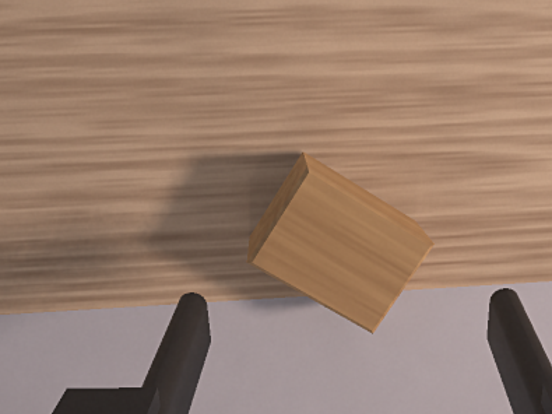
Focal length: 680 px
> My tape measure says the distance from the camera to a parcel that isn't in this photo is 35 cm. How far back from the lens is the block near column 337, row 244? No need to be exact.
21 cm.
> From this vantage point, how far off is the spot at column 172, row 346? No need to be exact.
14 cm.
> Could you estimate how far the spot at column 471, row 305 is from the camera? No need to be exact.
25 cm.
